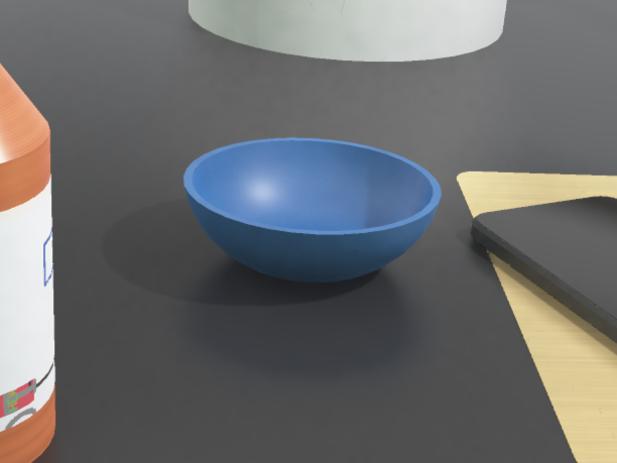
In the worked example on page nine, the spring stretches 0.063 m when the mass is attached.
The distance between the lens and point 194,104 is 0.683 m.
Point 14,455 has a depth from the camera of 0.382 m.
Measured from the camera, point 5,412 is 0.375 m away.
